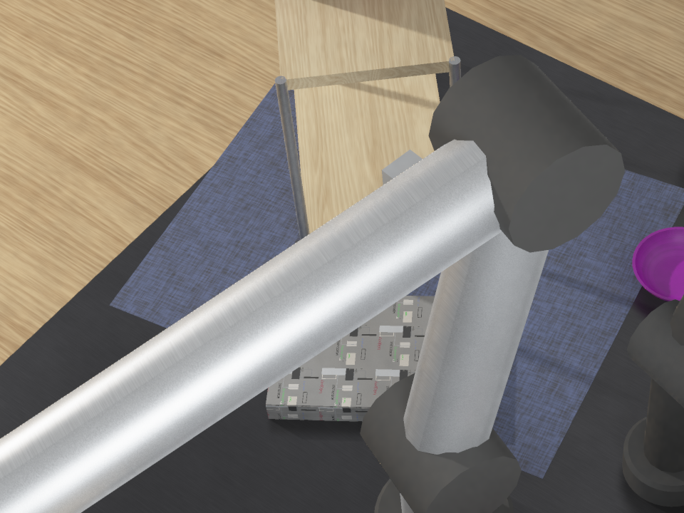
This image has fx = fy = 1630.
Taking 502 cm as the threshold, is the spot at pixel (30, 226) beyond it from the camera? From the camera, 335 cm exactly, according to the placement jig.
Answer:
no
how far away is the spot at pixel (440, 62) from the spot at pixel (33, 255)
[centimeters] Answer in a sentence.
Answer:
It comes to 179 cm.
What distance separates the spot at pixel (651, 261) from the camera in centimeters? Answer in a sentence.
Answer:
It's 186 cm away.
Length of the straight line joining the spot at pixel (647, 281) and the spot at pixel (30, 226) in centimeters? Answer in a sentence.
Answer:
It comes to 181 cm.
